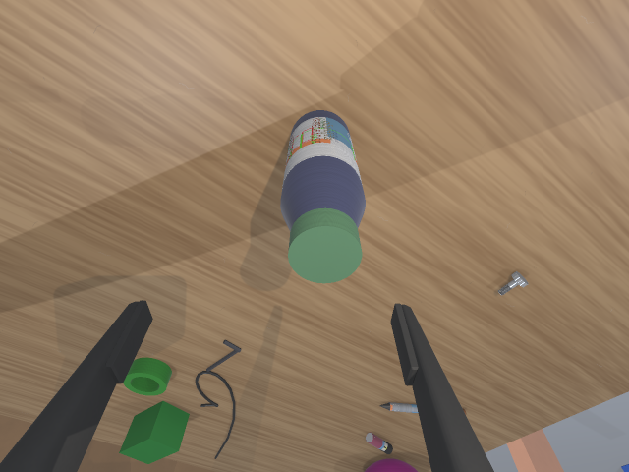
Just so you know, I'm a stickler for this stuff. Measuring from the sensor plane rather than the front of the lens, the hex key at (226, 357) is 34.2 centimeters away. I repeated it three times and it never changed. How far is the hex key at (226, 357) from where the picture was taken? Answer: 34.2 centimeters
